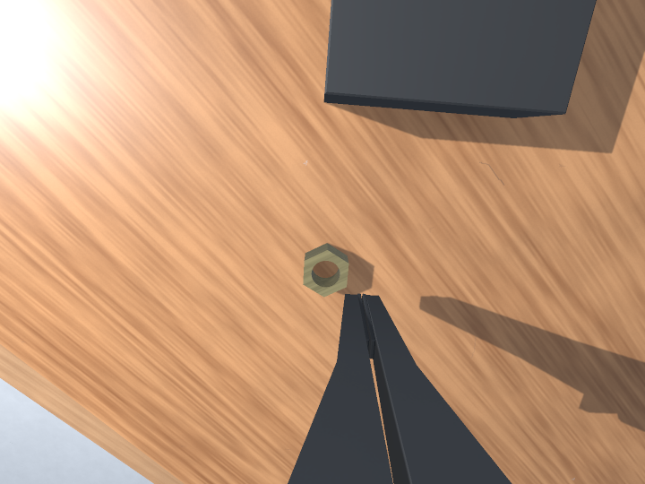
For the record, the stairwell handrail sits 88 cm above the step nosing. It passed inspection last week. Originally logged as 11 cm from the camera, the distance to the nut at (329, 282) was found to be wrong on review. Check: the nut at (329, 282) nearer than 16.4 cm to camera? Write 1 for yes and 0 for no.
0

